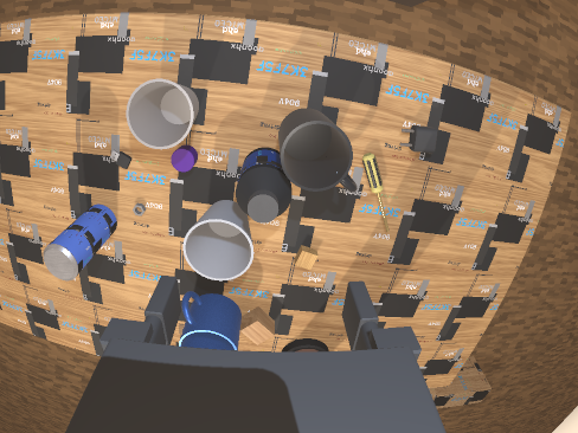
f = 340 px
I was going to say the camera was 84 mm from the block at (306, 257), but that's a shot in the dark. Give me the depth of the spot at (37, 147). 406 mm
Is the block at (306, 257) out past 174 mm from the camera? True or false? True
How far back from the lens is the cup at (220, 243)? 462 mm
